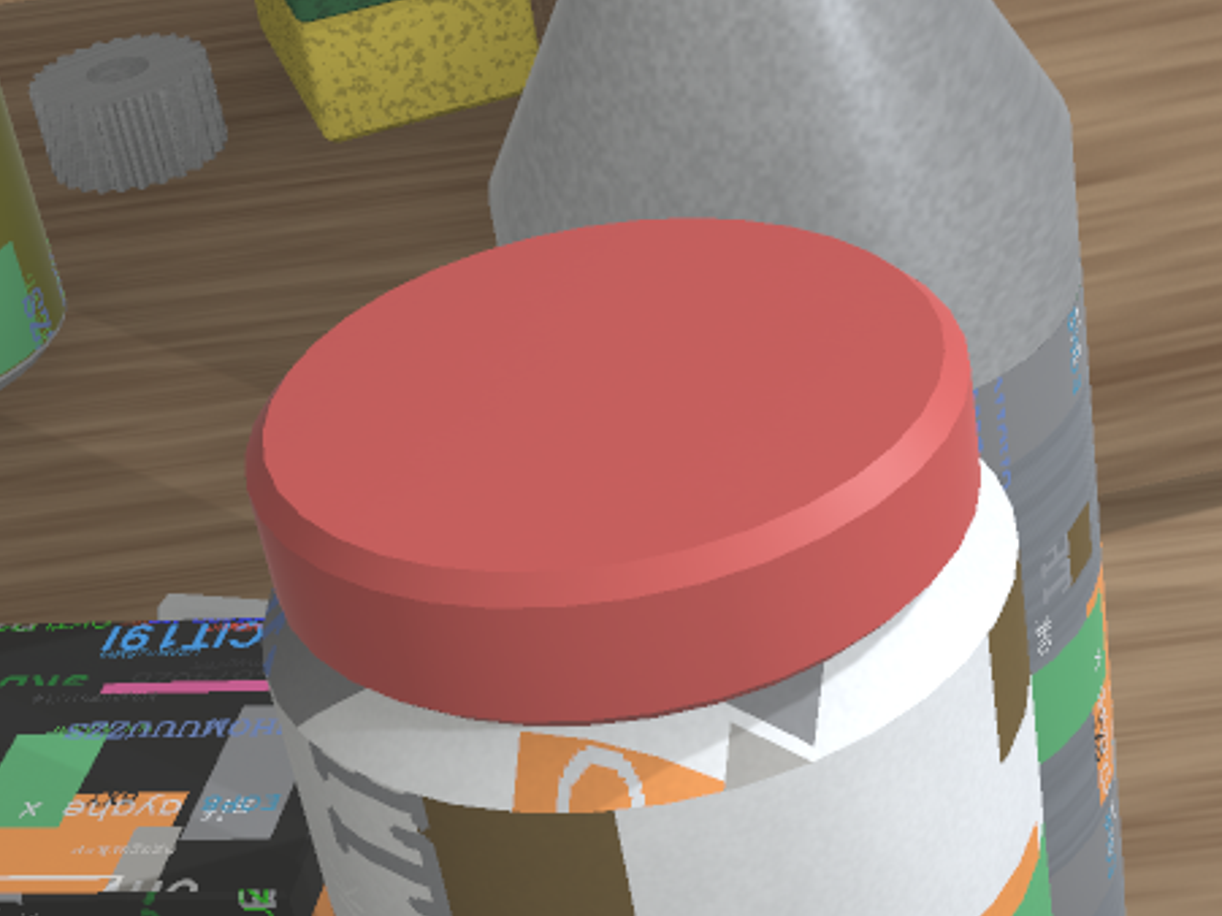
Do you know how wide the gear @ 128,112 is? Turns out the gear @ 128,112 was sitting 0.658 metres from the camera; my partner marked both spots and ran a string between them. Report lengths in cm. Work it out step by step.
Distance from the camera ≈ 65.8 cm, as given
Edge pixels: (43, 136), (216, 91)
Apparent size = √((216 - 43)² + (136 - 91)²) = 179 px
Focal length ≈ 2680 px
Real size = distance from the camera × apparent size / focal length = 65.8 × 179 / 2680 = 4.4 cm
